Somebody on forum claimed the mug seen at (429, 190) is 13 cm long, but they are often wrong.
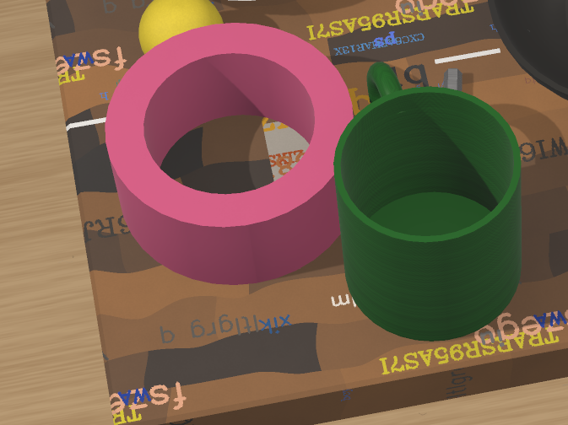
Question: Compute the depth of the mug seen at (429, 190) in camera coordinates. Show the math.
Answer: Actual span ≈ 11.3 cm
Edge pixels: (427, 87), (427, 341)
Span in the image = 341 − 87 = 254 px
Focal length ≈ 2740 px
Distance = focal length × actual span ÷ span in the image = 2740 × 11.3 ÷ 254 = 121.9 cm
